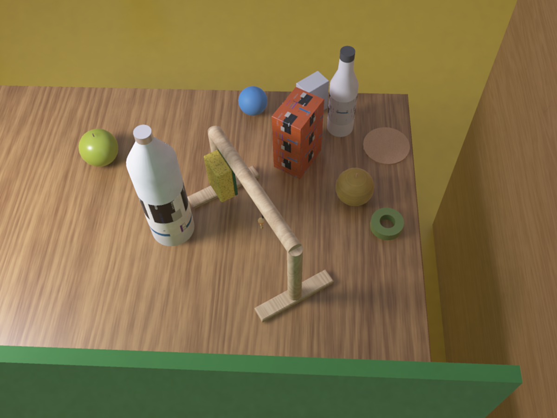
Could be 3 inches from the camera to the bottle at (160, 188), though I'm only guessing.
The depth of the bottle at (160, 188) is 42 inches.
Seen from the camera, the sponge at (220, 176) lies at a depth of 45 inches.
